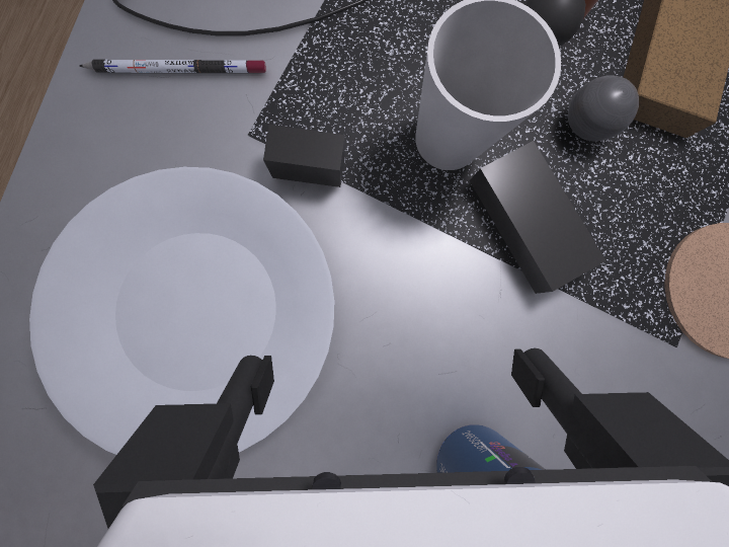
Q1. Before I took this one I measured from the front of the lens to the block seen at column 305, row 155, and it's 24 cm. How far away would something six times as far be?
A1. 144 cm.

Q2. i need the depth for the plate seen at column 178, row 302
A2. ~25.3 cm.

